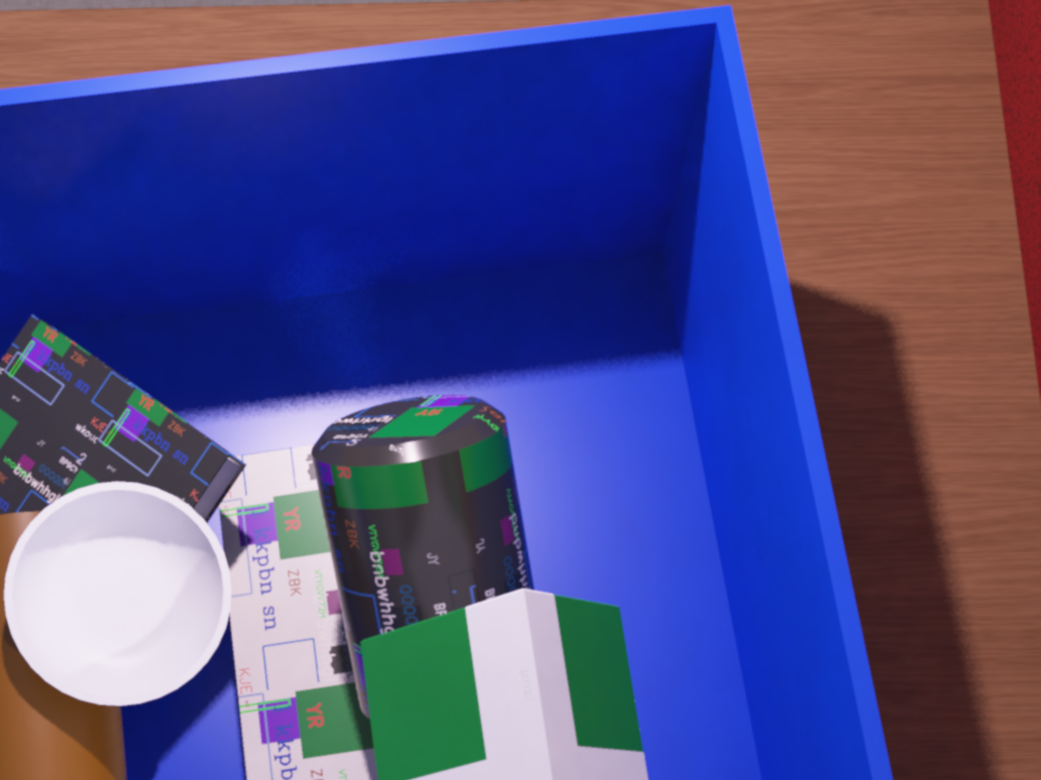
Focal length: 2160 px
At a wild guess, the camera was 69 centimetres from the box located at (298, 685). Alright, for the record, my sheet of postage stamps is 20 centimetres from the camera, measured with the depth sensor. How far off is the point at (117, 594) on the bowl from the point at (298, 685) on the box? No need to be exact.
Around 11 centimetres.
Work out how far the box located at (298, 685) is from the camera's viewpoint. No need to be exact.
Around 93 centimetres.
